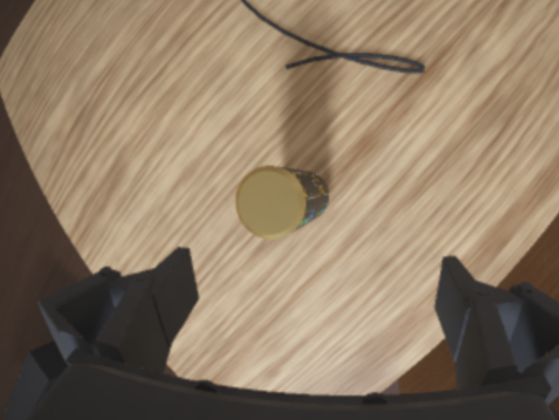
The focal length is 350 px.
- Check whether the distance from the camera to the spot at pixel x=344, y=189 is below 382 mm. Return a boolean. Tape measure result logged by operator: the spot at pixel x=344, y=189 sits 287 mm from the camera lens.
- true
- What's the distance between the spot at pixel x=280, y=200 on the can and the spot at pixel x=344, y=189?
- 109 mm
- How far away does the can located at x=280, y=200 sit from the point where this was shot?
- 193 mm
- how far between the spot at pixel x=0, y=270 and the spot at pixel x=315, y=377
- 1750 mm
